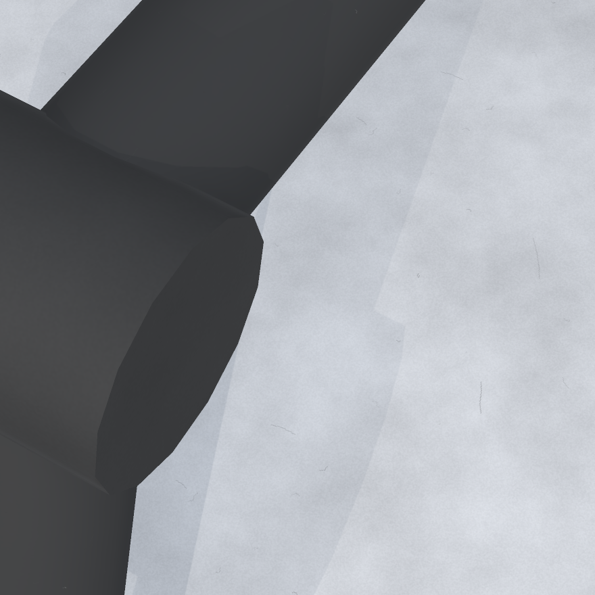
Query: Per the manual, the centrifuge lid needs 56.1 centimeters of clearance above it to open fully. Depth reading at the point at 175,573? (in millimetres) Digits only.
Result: 866
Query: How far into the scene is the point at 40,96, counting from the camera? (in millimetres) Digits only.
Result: 985
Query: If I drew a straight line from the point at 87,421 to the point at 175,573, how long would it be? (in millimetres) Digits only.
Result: 467
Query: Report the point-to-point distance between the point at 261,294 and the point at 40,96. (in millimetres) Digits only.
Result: 141
